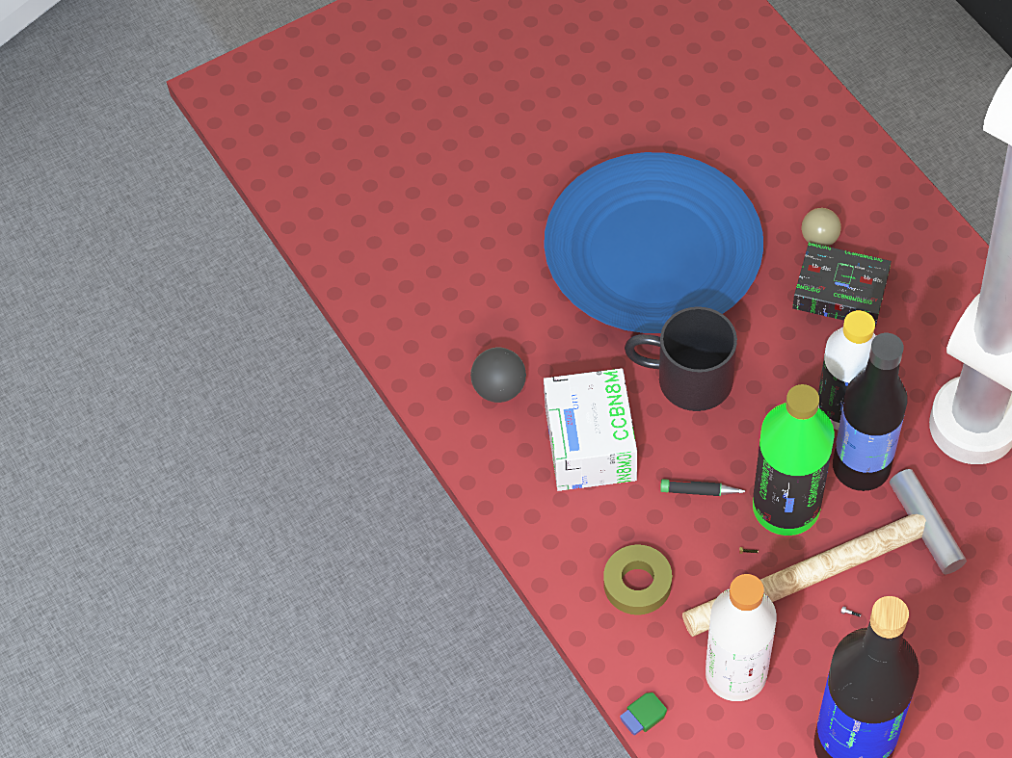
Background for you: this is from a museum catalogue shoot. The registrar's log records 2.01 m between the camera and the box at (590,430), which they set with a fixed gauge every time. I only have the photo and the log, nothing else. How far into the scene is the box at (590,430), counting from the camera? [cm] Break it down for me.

Depth = 201.0 cm (as stated)
So the depth is 201.0 cm.
